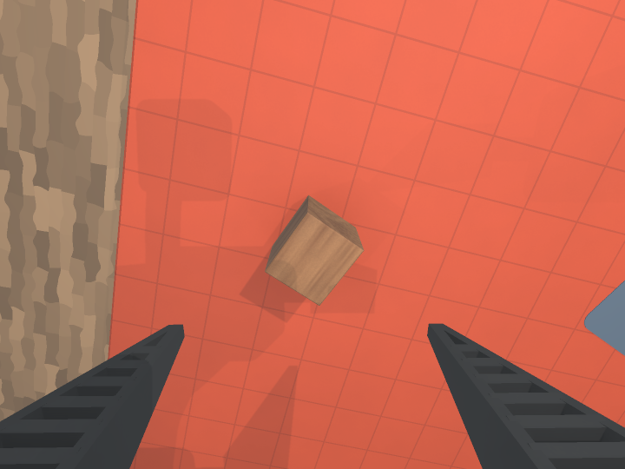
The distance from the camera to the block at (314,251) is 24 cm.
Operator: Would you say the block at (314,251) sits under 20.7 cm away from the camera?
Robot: no
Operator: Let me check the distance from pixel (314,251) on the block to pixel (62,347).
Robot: 181.6 cm
